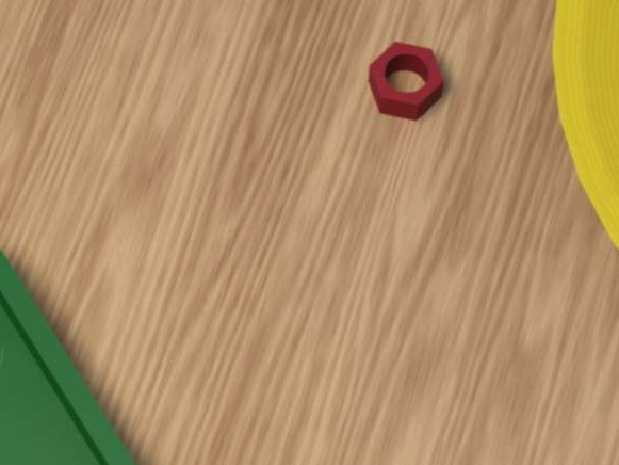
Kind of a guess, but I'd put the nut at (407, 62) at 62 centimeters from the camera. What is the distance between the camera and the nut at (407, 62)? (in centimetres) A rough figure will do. 71 centimeters.
